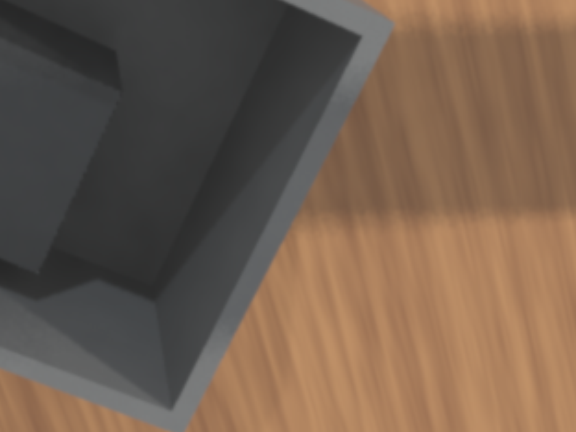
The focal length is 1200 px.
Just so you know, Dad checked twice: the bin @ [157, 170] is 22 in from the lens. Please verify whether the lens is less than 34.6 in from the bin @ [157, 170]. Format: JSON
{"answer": true}
